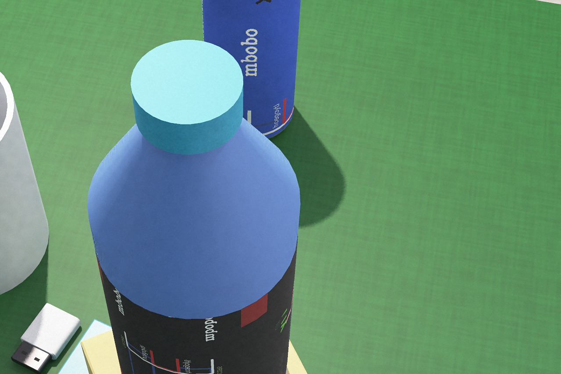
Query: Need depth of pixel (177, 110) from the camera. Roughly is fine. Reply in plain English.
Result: Close to 27 cm.
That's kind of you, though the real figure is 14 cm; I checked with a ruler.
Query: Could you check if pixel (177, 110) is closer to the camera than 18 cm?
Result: yes
